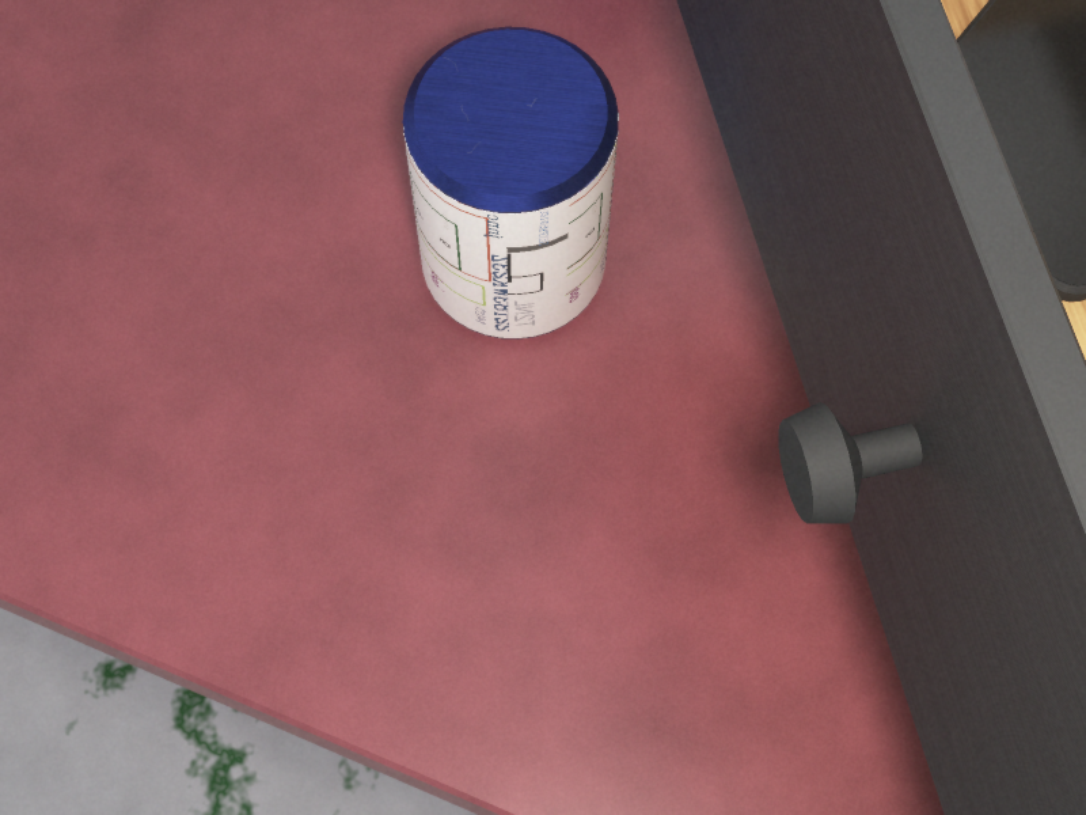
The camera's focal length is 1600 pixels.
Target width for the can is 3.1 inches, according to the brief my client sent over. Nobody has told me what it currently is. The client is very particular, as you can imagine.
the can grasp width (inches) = 2.8
